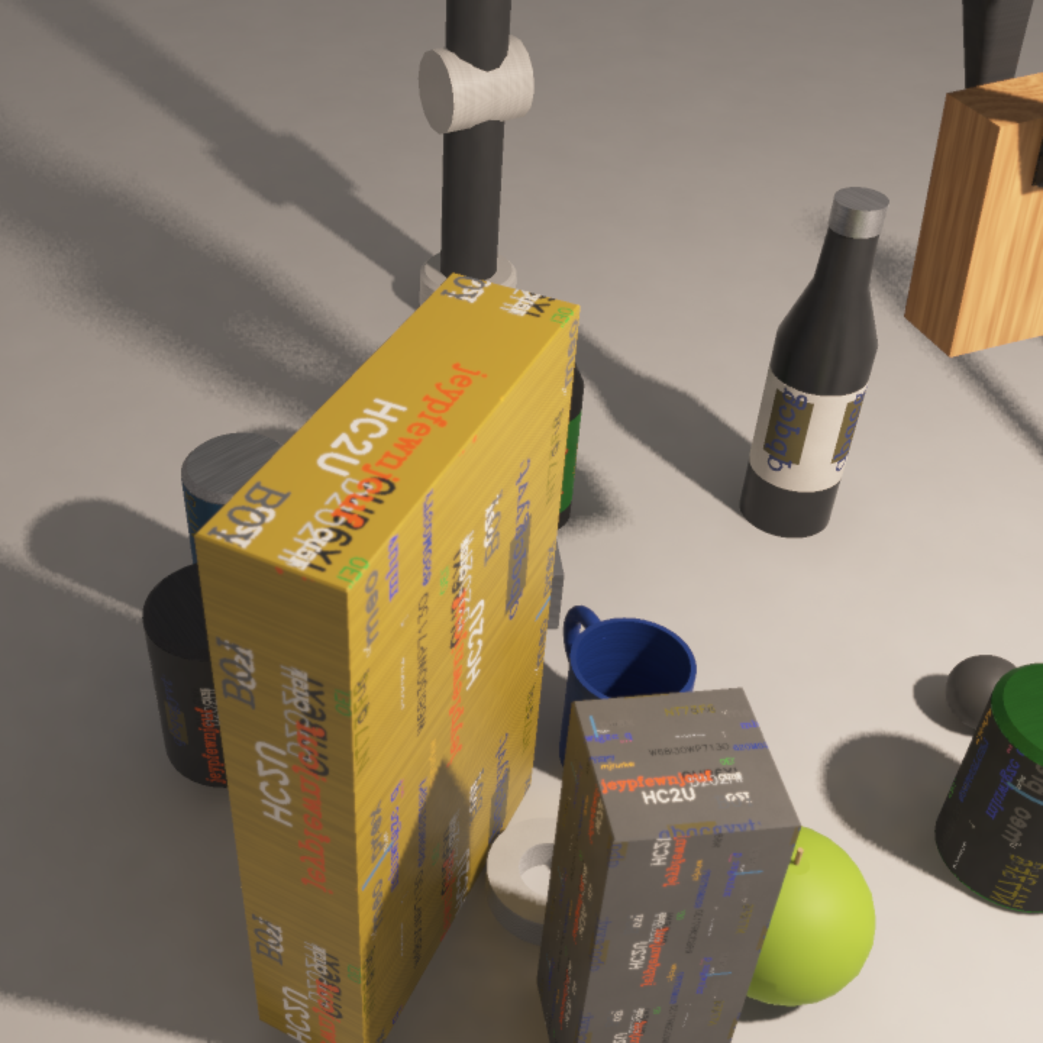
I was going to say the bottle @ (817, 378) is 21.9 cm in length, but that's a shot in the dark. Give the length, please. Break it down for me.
Distance: about 80.9 cm
Edge pixels: (774, 535), (868, 188)
Size in pixels = sqrt((868 - 774)^2 + (535 - 188)^2) = 360 px
Focal length: about 1310 px
Actual size = distance * size in pixels / focal length = 80.9 * 360 / 1310 = 22.2 cm
